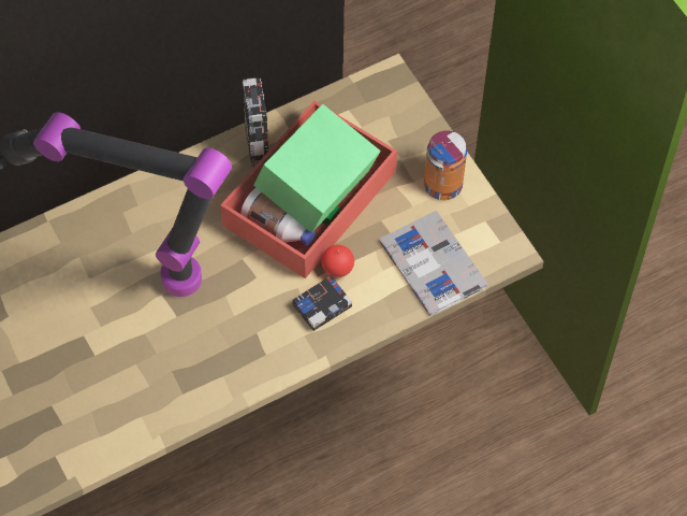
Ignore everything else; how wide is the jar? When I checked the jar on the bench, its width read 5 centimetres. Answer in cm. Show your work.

Real size = 5.0 cm, as given
No estimate is needed, so the answer is 5.0 cm.
